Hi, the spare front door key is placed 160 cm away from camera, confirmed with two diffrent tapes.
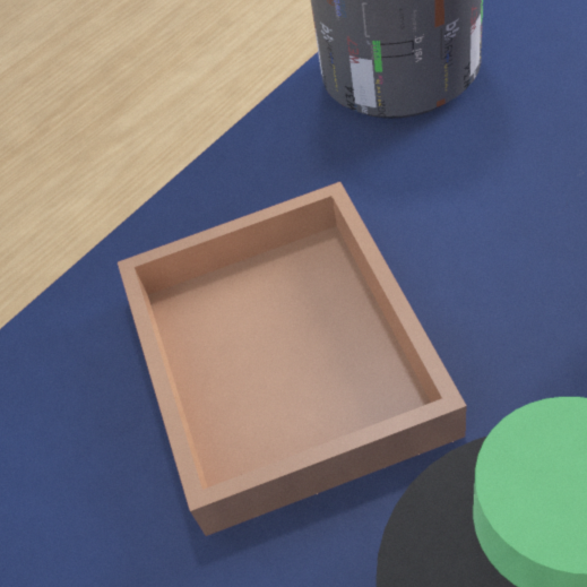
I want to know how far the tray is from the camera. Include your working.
Real size ≈ 9.6 cm
Opposite edges: (158, 400), (409, 304)
Size in the image = √((409 − 158)² + (400 − 304)²) = 269 px
Focal length ≈ 810 px
Depth = focal length × real size ÷ size in the image = 810 × 9.6 ÷ 269 = 28.9 cm
